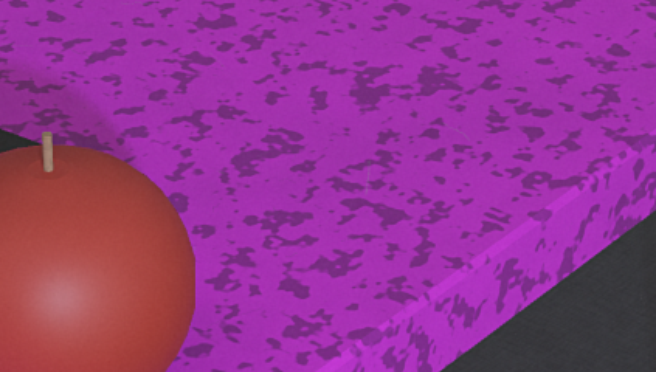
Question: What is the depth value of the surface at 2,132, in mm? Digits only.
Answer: 885

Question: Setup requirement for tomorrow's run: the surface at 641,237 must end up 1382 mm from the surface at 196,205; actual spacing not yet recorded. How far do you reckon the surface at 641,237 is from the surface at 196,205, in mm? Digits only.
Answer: 1435

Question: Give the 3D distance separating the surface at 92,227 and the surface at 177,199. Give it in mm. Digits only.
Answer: 135

